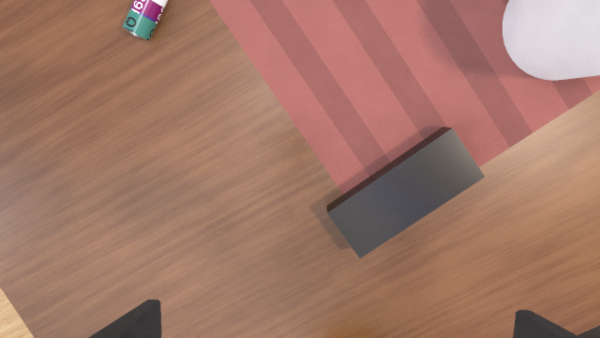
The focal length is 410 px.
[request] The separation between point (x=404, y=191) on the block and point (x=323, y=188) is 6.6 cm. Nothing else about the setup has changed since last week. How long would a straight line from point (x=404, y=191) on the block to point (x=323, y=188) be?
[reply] 6.6 cm
